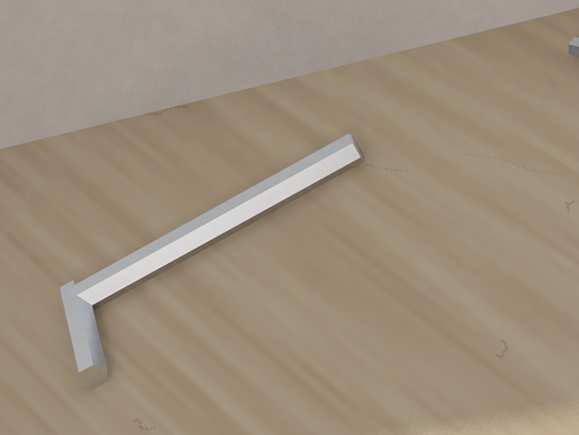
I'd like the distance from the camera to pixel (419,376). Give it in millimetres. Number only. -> 505
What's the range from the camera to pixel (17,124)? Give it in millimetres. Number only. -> 623
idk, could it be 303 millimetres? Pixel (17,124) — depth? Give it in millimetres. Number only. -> 623
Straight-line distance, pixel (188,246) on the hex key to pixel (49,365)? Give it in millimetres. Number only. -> 44
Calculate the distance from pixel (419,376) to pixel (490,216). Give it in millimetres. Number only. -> 45
